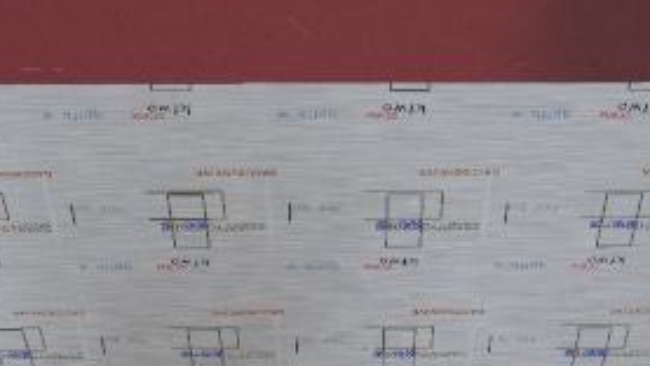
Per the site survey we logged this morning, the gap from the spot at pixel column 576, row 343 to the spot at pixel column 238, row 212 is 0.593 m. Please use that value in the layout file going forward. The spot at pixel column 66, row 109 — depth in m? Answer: 1.708 m.
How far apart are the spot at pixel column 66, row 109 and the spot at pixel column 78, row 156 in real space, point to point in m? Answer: 0.085 m.
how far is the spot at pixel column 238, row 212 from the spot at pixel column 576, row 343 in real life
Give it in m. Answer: 0.593 m.
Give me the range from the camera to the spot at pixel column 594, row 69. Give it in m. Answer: 0.495 m.
